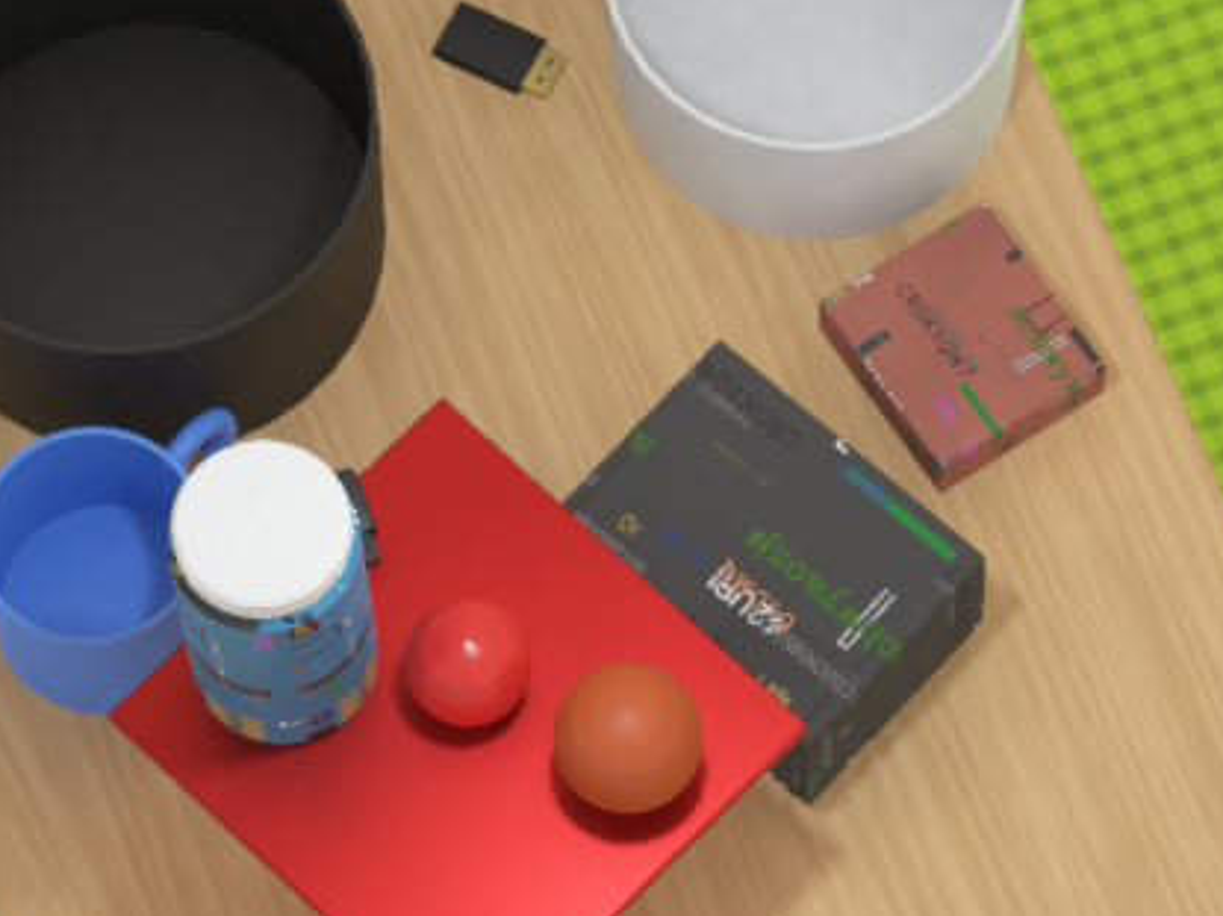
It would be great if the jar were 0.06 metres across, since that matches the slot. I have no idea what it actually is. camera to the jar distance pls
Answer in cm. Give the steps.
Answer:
Actual size ≈ 6.8 cm
Edge pixels: (182, 610), (364, 573)
Size in pixels = √((364 − 182)² + (610 − 573)²) = 186 px
Focal length ≈ 7820 px
Depth = focal length × actual size ÷ size in pixels = 7820 × 6.8 ÷ 186 = 285.9 cm
